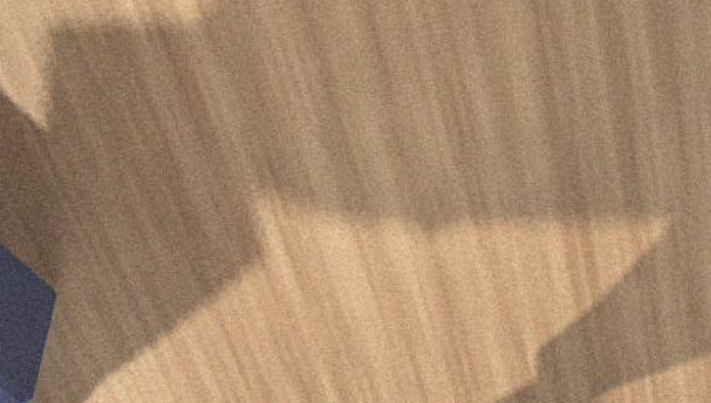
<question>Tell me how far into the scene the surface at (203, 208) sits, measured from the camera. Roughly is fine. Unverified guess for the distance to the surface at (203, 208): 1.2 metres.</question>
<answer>0.13 metres or so.</answer>
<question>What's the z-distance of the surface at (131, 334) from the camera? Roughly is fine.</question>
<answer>I'd say 0.13 metres.</answer>
